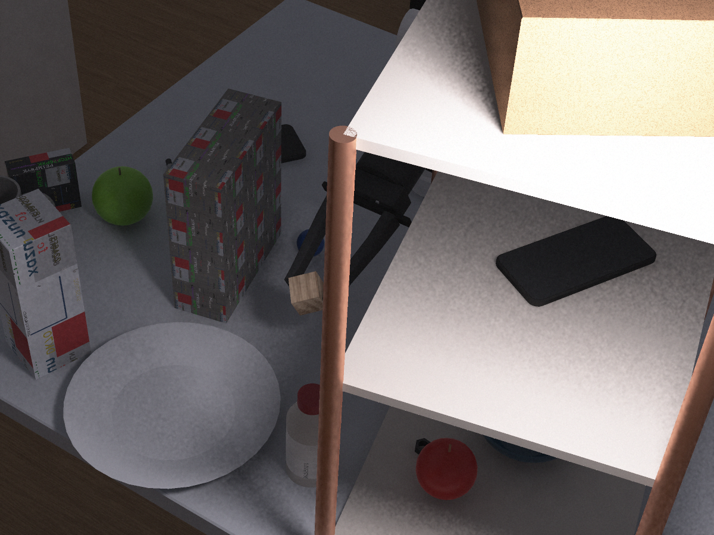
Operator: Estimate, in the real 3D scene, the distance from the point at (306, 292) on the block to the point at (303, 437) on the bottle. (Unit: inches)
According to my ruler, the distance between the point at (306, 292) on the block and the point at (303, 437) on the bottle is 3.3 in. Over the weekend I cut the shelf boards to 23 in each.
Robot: 3.3 in.
